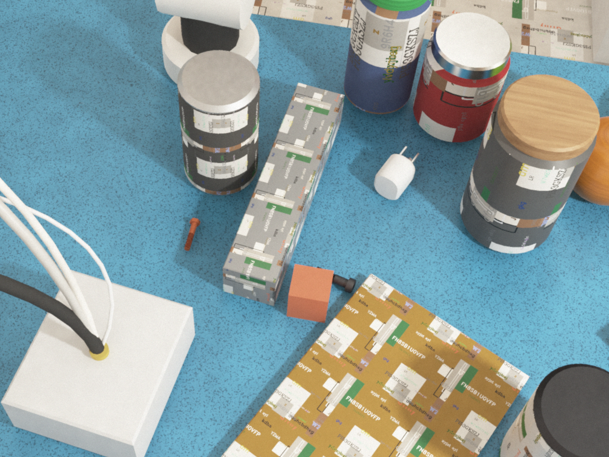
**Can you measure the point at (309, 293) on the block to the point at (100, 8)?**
Somewhere around 40 cm.

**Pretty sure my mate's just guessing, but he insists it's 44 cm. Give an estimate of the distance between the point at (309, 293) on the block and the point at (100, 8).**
Around 40 cm, point to point.

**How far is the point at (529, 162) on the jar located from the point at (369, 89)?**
20.4 cm or so.

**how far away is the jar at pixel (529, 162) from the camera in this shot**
Depth: 71.4 cm.

